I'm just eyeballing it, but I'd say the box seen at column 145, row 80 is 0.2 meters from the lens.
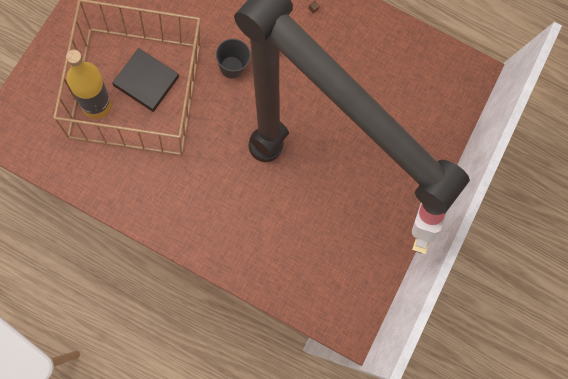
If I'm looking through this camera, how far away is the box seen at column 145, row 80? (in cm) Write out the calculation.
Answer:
True span ≈ 13.1 cm
Edges: (124, 65), (166, 93)
Span in pixels = √((166 − 124)² + (93 − 65)²) = 50 px
Focal length ≈ 610 px
Distance from the camera = focal length × true span / span in pixels = 610 × 13.1 / 50 = 159.8 cm
